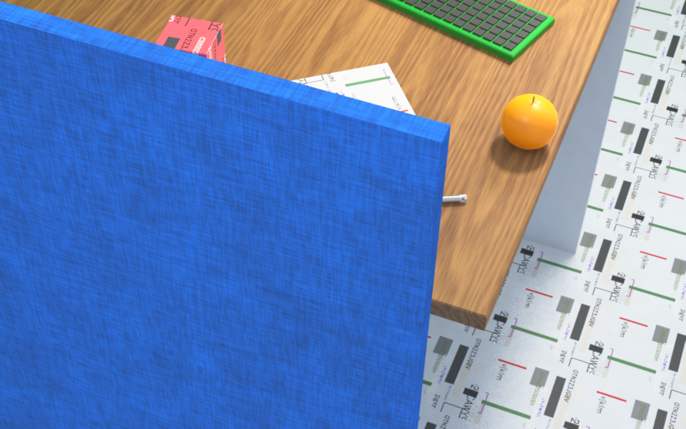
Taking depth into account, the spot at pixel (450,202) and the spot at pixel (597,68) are 88 cm apart.
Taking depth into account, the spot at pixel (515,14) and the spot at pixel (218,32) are 57 cm apart.
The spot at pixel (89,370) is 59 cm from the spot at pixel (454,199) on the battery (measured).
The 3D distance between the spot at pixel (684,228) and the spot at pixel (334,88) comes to 136 cm.
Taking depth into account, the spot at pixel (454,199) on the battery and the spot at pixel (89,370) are 59 cm apart.
